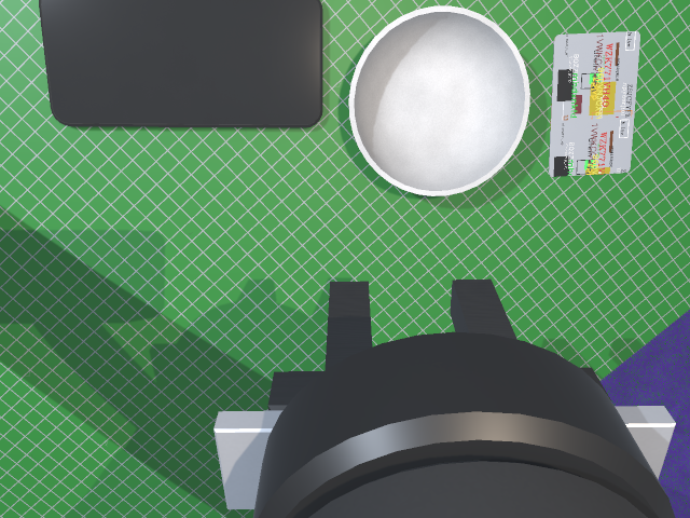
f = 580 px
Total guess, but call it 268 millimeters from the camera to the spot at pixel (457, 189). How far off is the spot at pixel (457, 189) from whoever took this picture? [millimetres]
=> 341 millimeters
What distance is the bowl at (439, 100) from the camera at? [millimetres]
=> 354 millimeters
